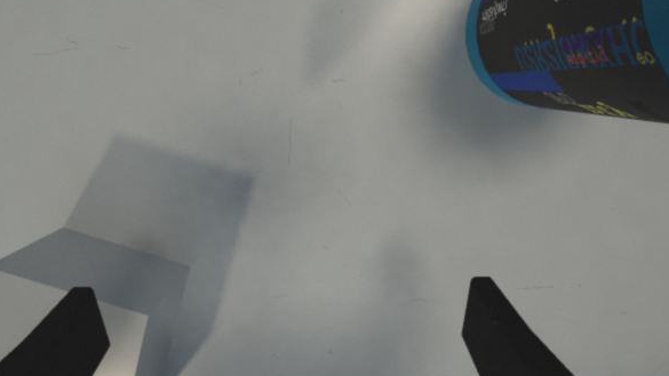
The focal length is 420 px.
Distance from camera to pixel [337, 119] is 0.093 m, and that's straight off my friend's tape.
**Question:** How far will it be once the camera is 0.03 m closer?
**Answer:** 0.063 m

